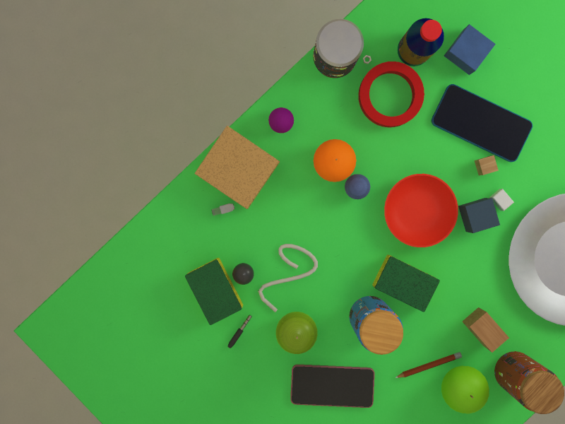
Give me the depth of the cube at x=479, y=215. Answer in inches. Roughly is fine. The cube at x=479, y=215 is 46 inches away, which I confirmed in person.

46

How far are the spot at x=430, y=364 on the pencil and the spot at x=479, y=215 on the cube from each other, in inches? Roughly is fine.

11

